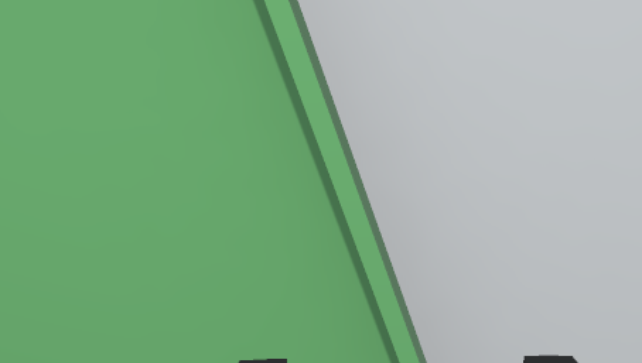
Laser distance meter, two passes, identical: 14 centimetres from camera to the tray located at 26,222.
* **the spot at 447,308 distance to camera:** 15 centimetres
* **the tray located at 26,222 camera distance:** 14 centimetres
